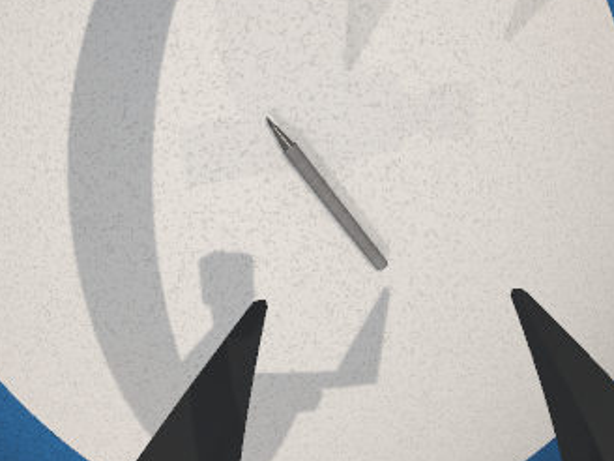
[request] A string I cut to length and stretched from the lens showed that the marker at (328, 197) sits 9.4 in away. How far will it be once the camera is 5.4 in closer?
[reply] 4 in
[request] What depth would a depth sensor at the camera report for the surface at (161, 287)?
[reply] About 10.1 in
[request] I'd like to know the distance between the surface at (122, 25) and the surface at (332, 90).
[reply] About 6.7 in
